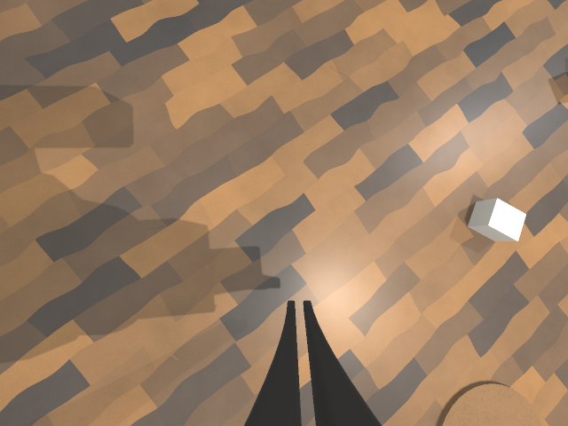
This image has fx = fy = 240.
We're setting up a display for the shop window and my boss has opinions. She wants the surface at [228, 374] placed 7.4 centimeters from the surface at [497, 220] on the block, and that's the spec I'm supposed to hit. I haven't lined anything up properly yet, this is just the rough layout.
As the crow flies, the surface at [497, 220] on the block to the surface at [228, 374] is 23.6 centimeters.
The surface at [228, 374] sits 17 centimeters from the camera.
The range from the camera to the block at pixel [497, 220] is 19.4 centimeters.
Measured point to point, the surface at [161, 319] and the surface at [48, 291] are 7.5 centimeters apart.
